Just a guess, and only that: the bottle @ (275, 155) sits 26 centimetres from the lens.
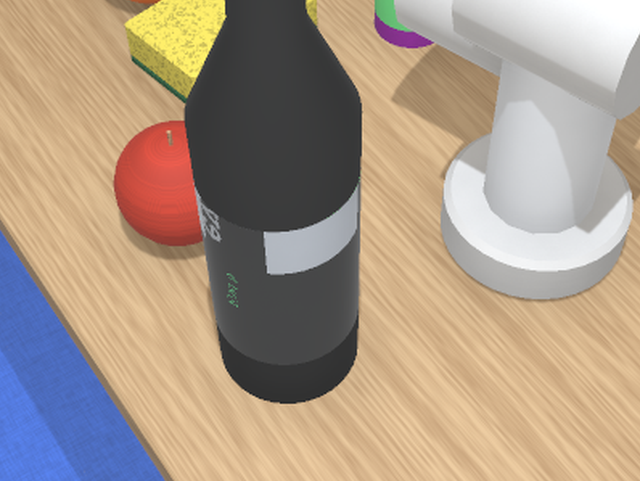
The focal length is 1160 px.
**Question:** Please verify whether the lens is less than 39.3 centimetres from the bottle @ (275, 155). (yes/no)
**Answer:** no

